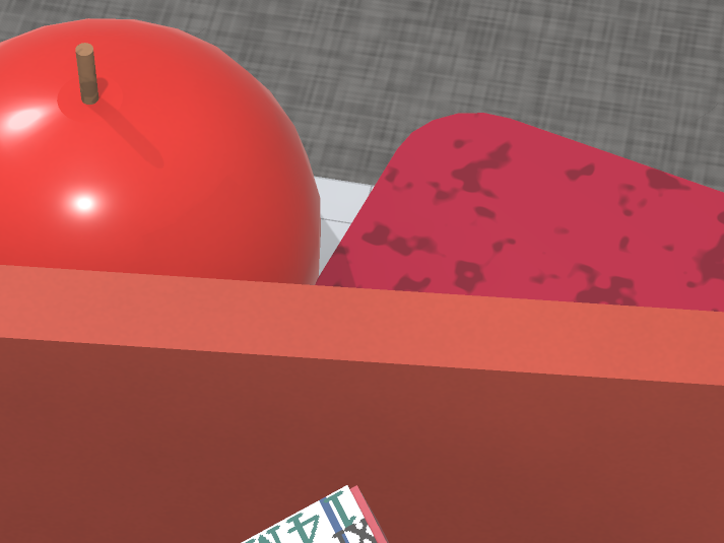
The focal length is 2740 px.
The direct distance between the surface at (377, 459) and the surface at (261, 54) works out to 132.6 centimetres.
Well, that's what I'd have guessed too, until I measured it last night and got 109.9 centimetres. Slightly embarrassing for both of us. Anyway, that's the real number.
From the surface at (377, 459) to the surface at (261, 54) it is 109.9 centimetres.
